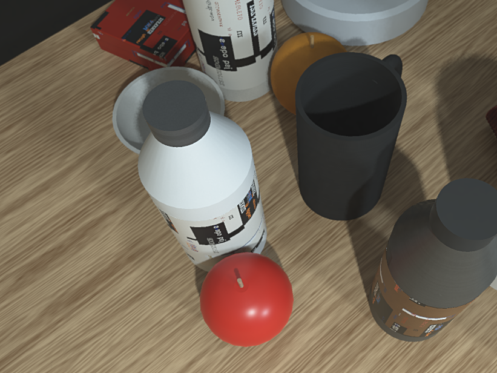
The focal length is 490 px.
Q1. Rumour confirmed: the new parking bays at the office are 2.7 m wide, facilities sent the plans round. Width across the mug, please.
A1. The physical width of the mug comes out to 0.06 m.

